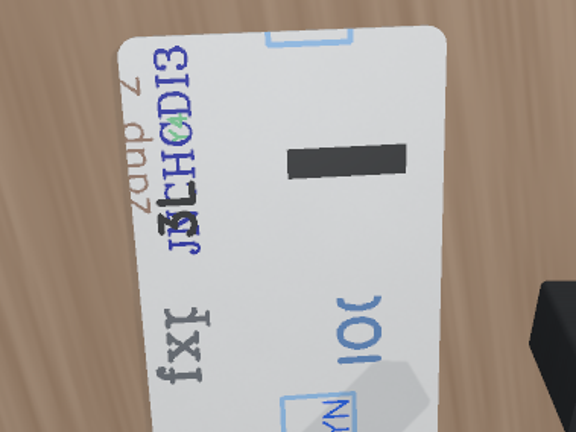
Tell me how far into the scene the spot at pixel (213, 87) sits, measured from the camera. 12.7 cm
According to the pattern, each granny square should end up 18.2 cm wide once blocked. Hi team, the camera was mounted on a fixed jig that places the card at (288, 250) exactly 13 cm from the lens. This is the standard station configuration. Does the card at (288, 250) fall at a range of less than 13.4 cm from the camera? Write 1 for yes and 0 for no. 1
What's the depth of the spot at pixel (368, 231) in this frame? 13 cm
